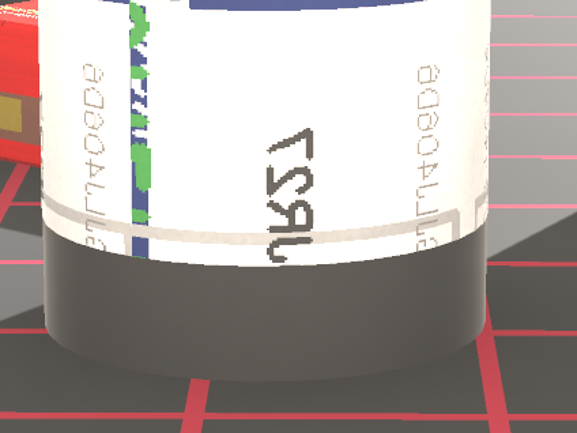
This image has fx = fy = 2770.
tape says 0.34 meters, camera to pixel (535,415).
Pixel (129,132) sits 0.35 meters from the camera.
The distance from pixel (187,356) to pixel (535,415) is 0.05 meters.
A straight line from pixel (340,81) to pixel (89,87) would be 0.03 meters long.
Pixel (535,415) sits 0.34 meters from the camera.
